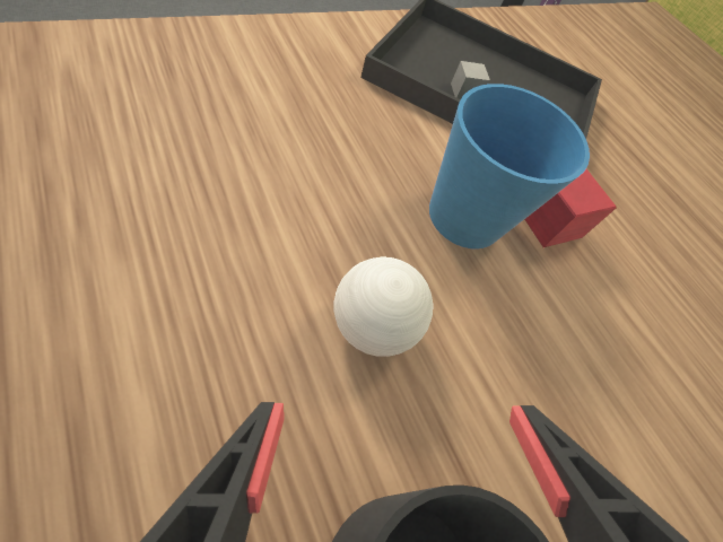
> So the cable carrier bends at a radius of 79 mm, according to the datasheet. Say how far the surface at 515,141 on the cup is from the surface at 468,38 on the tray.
Going straight from the surface at 515,141 on the cup to the surface at 468,38 on the tray covers 231 mm.
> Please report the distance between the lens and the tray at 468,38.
Seen from the camera, the tray at 468,38 lies at a depth of 462 mm.
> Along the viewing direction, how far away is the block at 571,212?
The distance between the lens and the block at 571,212 is 296 mm.
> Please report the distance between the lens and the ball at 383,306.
The ball at 383,306 is at a depth of 211 mm.
